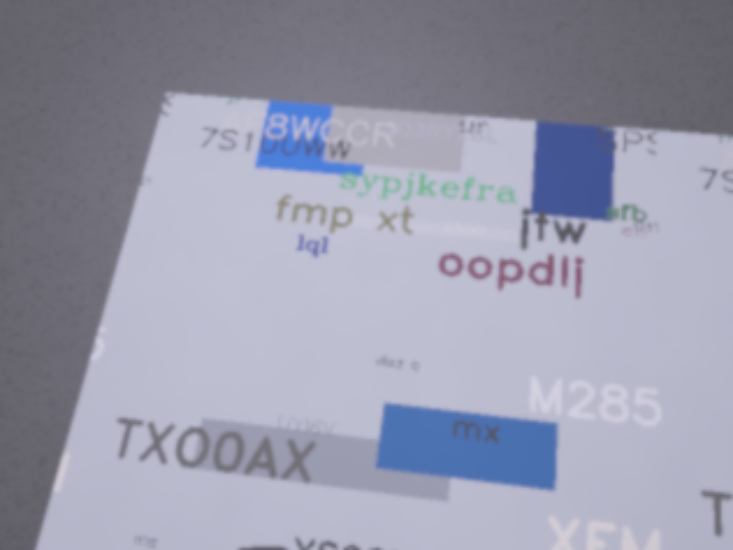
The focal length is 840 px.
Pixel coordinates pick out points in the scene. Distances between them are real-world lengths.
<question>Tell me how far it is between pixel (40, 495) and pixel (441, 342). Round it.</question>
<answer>4 inches</answer>
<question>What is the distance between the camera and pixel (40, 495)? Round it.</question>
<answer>8 inches</answer>
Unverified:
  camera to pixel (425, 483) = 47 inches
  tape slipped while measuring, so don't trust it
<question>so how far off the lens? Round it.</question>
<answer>8 inches</answer>
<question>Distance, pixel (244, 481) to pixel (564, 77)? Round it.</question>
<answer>6 inches</answer>
